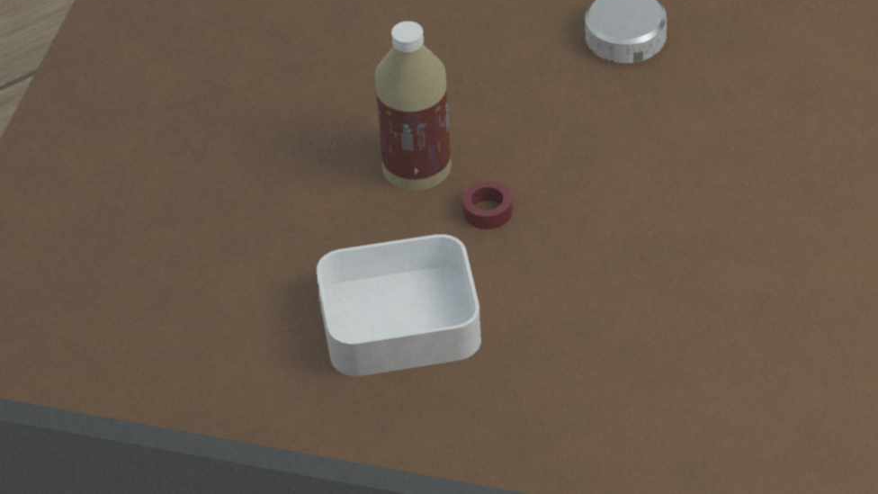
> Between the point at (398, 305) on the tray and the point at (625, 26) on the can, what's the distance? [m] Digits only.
0.43
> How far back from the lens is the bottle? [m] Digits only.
3.15
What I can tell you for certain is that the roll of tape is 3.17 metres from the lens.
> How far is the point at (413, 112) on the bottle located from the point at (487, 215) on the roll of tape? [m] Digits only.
0.13
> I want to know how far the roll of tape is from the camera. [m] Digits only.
3.17
